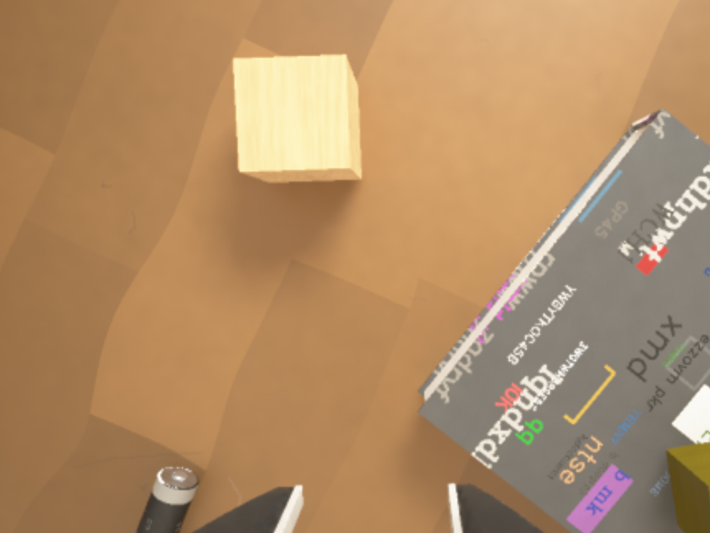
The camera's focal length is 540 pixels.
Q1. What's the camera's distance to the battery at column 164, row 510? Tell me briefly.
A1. 19.7 centimetres.

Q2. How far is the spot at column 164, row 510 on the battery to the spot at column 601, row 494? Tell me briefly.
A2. Somewhere around 14.9 centimetres.

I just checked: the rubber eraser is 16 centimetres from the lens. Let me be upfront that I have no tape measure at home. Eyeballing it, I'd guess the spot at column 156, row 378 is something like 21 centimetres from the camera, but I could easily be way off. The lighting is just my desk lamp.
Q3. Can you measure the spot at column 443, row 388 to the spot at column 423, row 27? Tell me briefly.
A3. It comes to 12.7 centimetres.

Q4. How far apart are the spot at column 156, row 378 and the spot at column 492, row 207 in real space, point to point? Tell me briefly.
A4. About 13.9 centimetres, straight-line.

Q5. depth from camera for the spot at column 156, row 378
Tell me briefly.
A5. I'd estimate 20.9 centimetres.

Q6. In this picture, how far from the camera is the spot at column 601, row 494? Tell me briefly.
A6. Depth: 16.9 centimetres.

